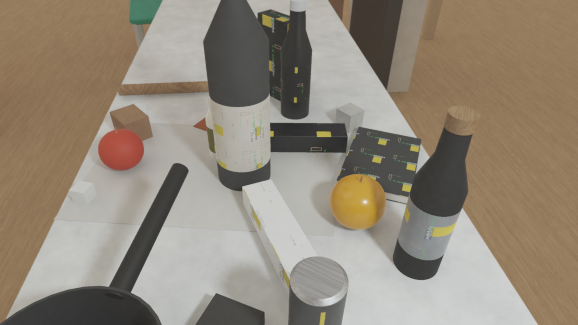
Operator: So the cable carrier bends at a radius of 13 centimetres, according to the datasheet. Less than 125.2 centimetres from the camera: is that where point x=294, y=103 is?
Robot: yep
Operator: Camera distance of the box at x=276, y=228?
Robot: 53.3 centimetres
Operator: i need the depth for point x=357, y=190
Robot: 54.3 centimetres
